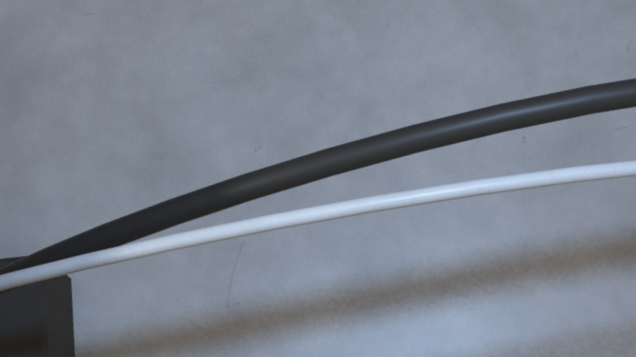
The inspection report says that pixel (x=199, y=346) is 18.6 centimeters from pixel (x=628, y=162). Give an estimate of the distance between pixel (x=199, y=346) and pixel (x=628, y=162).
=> 18.6 centimeters
